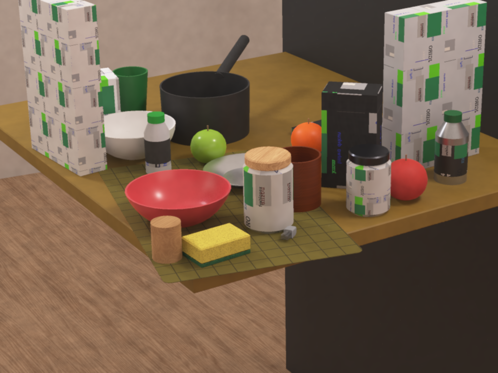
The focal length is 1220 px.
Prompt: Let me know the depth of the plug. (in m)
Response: Seen from the camera, the plug lies at a depth of 1.87 m.

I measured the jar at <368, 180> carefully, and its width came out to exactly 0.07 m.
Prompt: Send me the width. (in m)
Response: For the jar at <368, 180>, the width is 0.07 m.

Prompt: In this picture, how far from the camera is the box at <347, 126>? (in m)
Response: In camera coordinates, the box at <347, 126> has a depth of 2.02 m.

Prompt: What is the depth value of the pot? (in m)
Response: The z-distance from the camera to the pot is 2.25 m.

